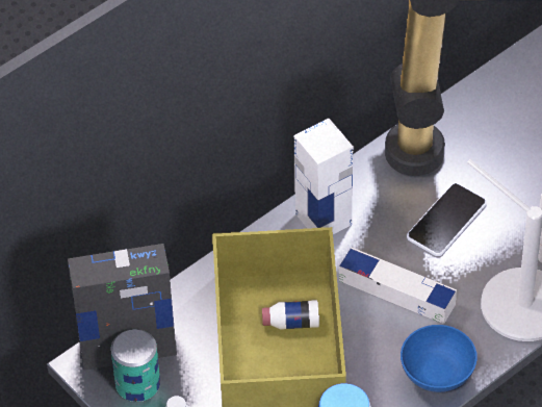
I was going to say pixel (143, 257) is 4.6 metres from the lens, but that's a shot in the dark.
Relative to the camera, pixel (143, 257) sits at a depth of 3.7 metres.
